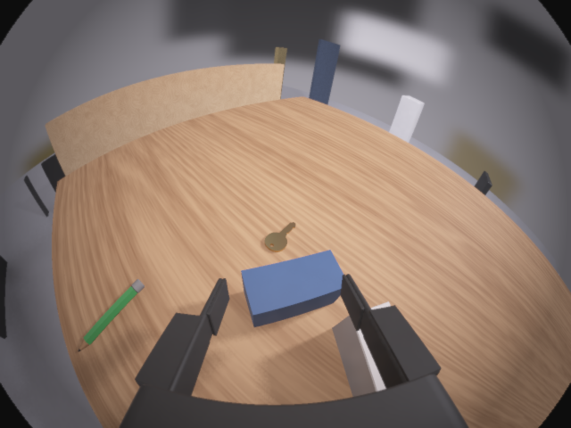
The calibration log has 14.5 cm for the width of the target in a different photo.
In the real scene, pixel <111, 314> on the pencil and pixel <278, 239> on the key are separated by 18.1 cm, point to point.
